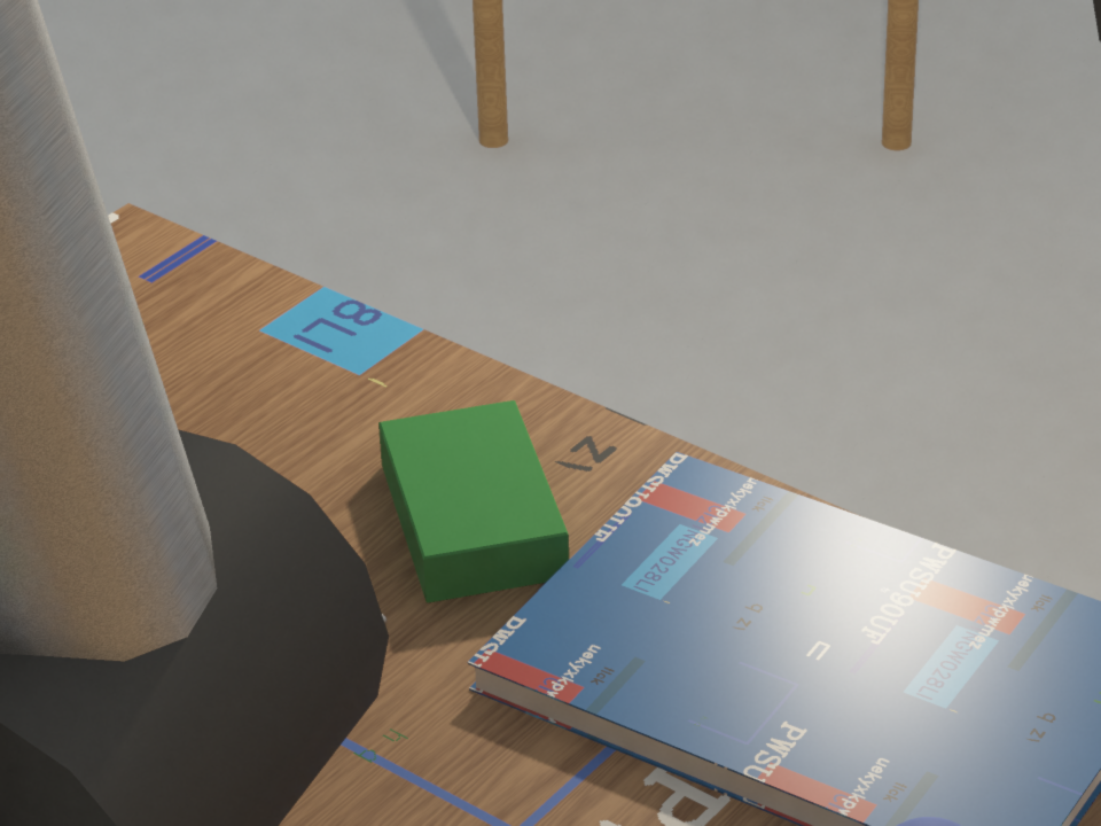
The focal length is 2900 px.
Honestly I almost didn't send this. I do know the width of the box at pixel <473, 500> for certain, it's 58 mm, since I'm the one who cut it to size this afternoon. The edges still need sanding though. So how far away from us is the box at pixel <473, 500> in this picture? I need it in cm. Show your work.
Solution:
Real span = 5.8 cm (as stated)
Opposite edges: (400, 522), (544, 475)
Apparent span = sqrt((544 - 400)^2 + (522 - 475)^2) = 151 px
Depth = focal length * real span / apparent span = 2900 * 5.8 / 151 = 111.4 cm
